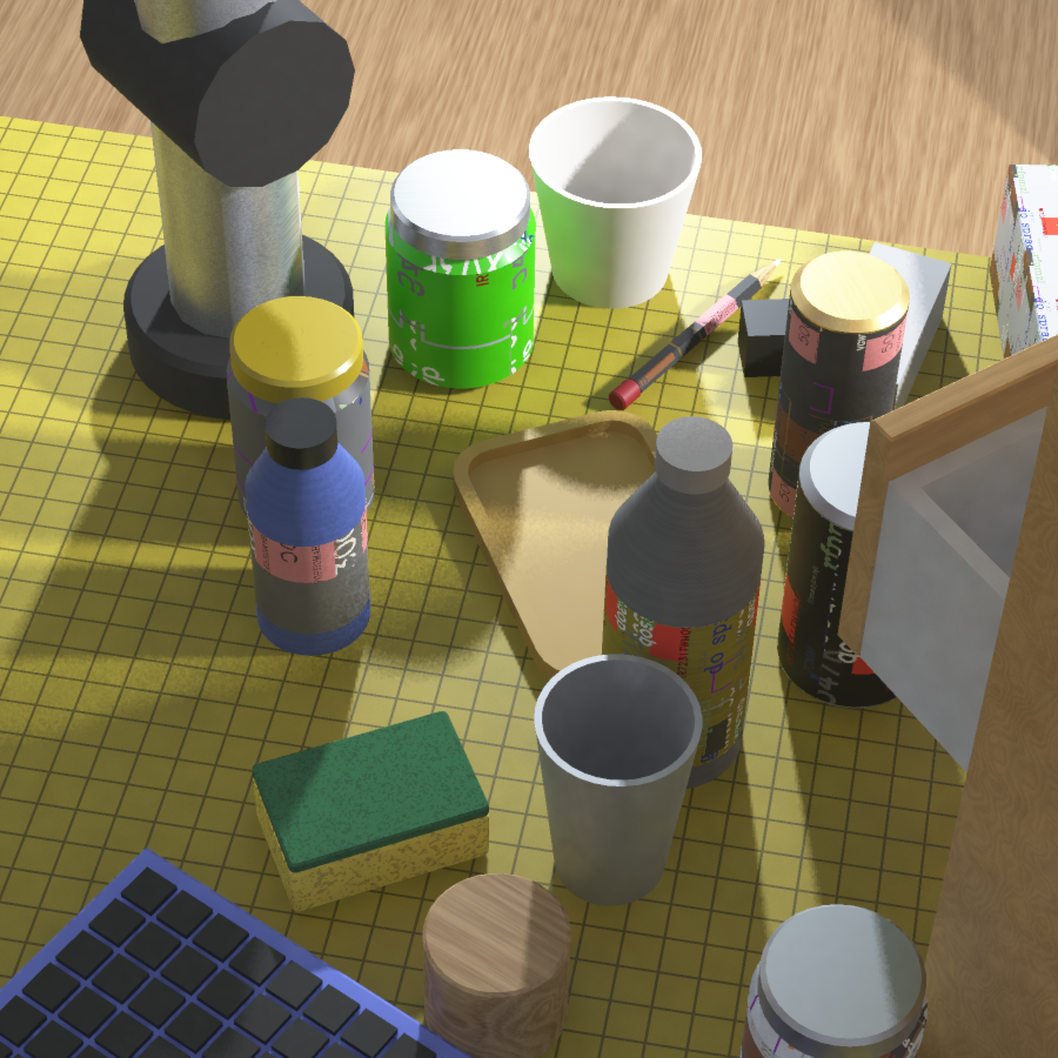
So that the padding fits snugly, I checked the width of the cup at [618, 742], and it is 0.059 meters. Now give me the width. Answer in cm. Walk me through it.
True size: about 5.9 cm (given)
No estimate is needed, so the answer is 5.9 cm.
